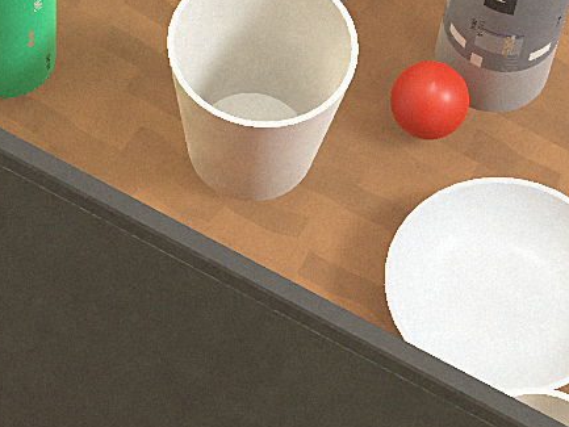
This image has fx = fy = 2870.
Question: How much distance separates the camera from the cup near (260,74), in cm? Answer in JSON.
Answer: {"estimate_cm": 144.8}

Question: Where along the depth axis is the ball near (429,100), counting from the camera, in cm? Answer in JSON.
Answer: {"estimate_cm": 142.7}

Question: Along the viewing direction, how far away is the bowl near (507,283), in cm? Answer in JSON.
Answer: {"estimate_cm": 141.8}

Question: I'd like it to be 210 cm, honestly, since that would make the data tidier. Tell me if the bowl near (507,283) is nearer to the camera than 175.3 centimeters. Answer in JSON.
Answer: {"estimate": true}

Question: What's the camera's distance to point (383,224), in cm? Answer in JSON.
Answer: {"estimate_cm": 143.4}

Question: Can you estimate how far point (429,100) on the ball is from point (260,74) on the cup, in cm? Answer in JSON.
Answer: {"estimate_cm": 8.7}

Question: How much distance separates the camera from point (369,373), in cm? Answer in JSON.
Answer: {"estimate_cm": 92.3}

